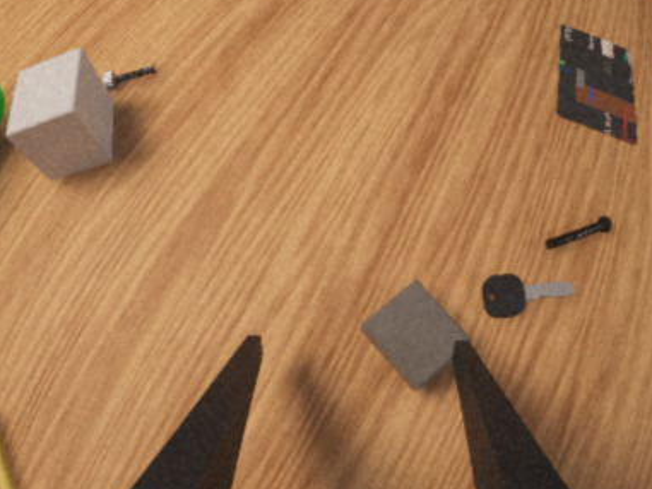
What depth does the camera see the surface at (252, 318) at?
7.4 in
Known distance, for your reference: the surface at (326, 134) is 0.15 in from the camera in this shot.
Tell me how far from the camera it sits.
0.15 in can't be right. It looks like about 8.7 in.
